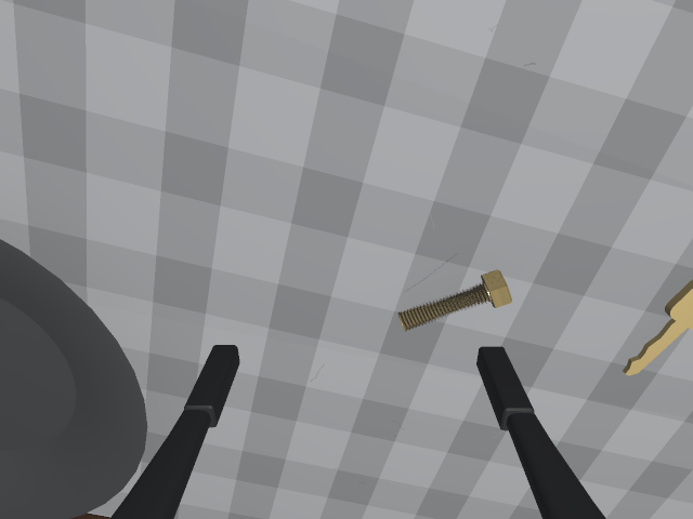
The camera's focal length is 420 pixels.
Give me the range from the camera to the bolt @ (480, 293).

6 inches.

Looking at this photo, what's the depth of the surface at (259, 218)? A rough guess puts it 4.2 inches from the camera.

6 inches.

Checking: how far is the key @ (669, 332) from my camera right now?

6.5 inches.

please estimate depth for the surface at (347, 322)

6.6 inches.

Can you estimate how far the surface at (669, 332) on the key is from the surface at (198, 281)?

7.2 inches.

